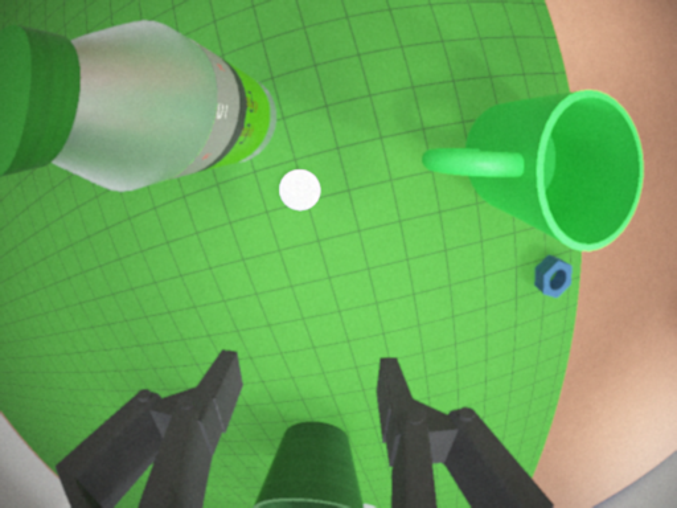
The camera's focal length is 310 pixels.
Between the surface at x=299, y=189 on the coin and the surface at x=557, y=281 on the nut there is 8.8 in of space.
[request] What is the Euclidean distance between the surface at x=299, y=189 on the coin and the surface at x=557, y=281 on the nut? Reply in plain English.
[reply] Between the surface at x=299, y=189 on the coin and the surface at x=557, y=281 on the nut, the distance is 8.8 in.
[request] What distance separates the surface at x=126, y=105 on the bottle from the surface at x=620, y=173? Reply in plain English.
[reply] Measured point to point, the surface at x=126, y=105 on the bottle and the surface at x=620, y=173 are 8.9 in apart.
